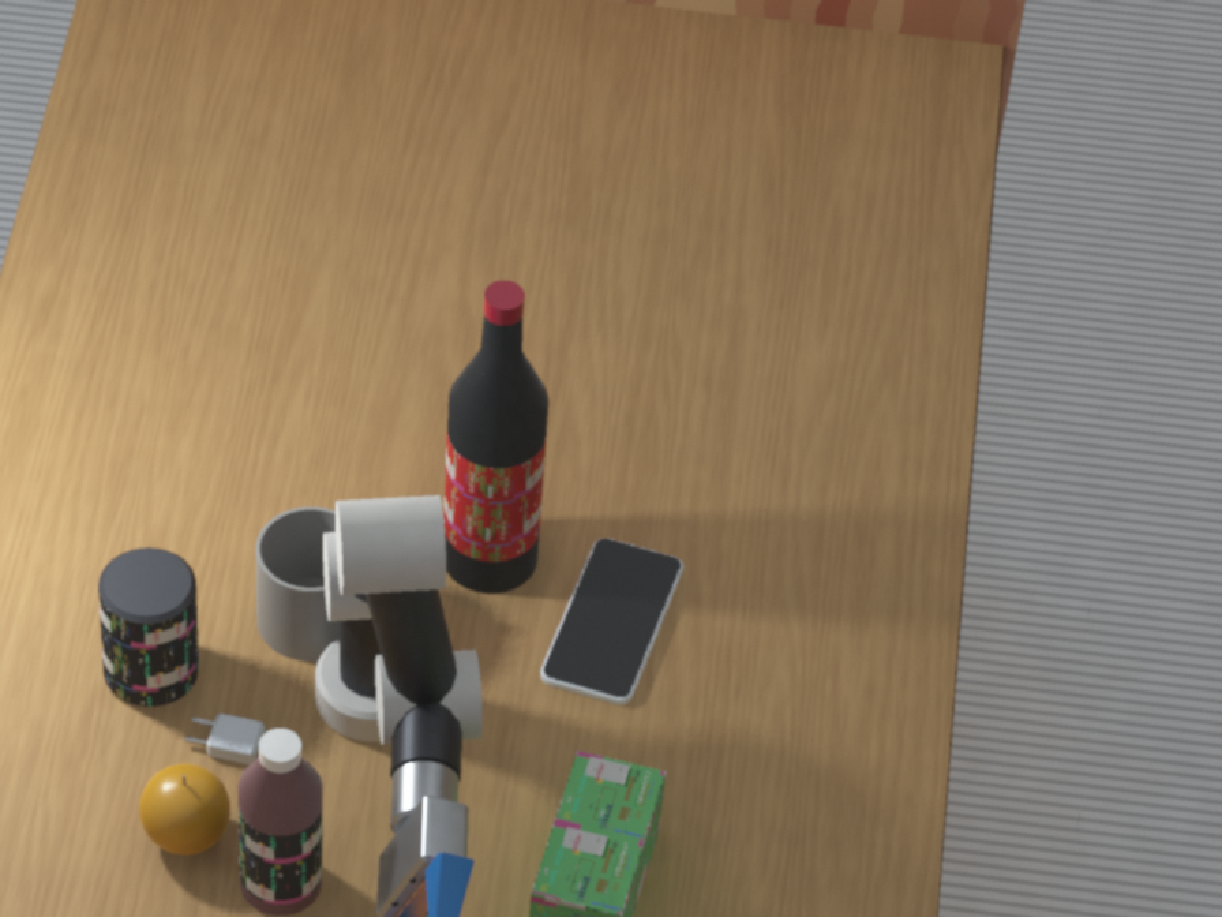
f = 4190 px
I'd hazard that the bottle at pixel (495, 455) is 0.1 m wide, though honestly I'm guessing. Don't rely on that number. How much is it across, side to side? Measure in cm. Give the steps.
Depth ≈ 316.9 cm
Opposite edges: (448, 434), (546, 439)
Apparent span = √((546 - 448)² + (439 - 434)²) = 98 px
Physical span = depth × apparent span / focal length = 316.9 × 98 / 4190 = 7.4 cm
